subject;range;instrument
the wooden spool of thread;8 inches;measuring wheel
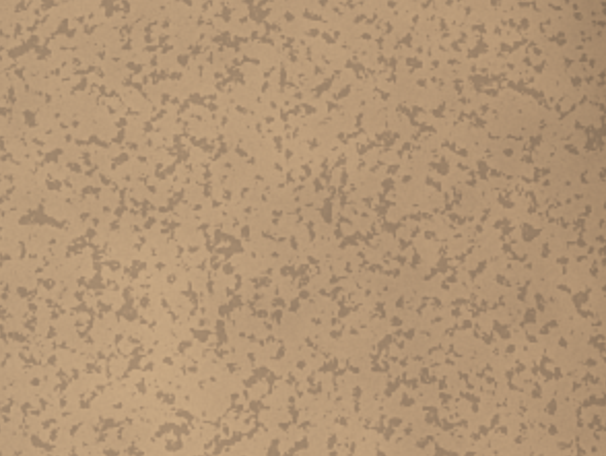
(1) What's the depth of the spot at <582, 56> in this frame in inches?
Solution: It's 13.8 inches away.
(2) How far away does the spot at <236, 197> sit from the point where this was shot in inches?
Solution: It's roughly 13.3 inches from the lens.
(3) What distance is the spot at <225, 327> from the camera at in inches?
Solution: Its depth is about 13.1 inches.
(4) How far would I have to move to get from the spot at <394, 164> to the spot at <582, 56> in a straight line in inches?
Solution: My estimate is 2.3 inches.
